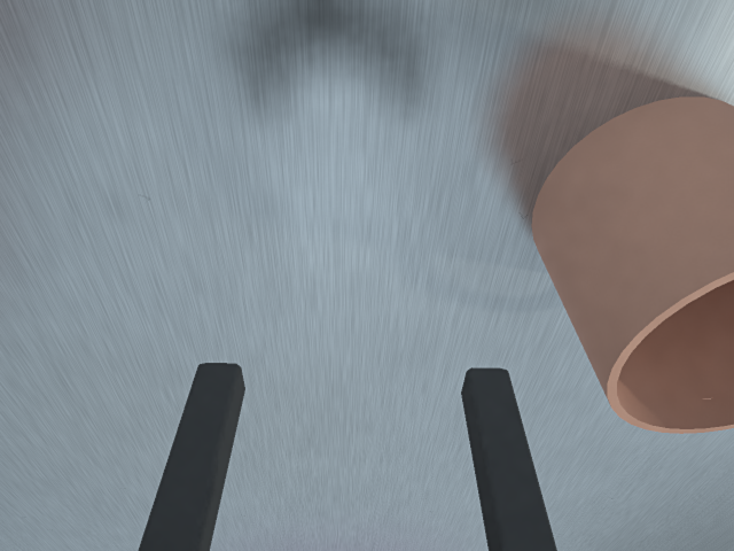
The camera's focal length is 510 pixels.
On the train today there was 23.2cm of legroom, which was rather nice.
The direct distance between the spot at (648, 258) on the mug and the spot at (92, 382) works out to 26.8cm.
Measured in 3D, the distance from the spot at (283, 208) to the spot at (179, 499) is 12.2cm.
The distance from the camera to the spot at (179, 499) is 10.7cm.
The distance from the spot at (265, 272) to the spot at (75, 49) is 10.7cm.
